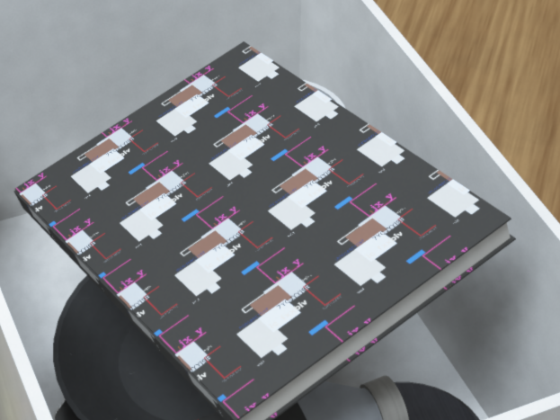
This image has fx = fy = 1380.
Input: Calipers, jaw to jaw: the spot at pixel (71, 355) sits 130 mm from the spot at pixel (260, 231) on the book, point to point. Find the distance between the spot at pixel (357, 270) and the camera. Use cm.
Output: About 47.1 cm.
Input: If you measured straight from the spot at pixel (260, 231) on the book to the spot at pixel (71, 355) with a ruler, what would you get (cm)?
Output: 13 cm.
